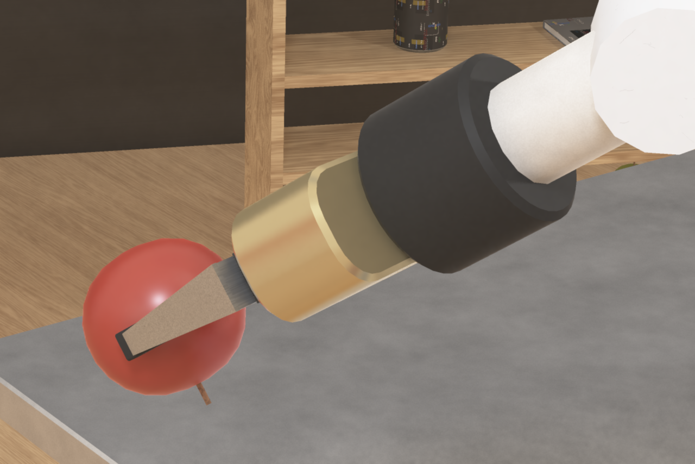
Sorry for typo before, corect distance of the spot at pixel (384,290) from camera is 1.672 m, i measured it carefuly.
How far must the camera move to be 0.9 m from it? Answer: 0.772 m
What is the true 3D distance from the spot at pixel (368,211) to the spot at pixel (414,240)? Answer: Around 0.022 m
